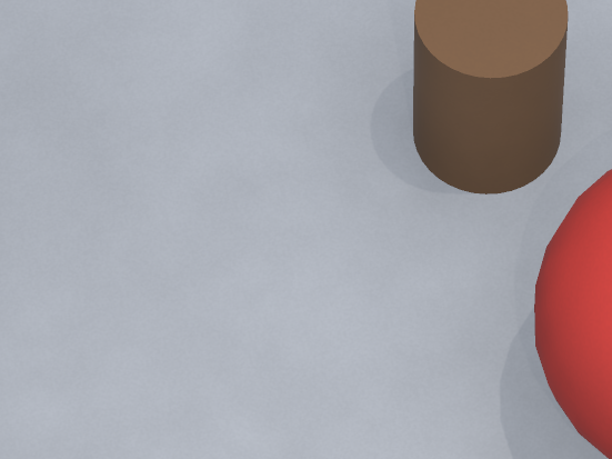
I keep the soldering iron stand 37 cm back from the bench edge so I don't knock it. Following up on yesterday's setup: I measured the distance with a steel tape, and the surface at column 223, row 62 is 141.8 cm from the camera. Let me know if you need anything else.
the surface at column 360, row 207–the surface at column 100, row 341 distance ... 8.4 cm
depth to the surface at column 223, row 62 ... 141.8 cm
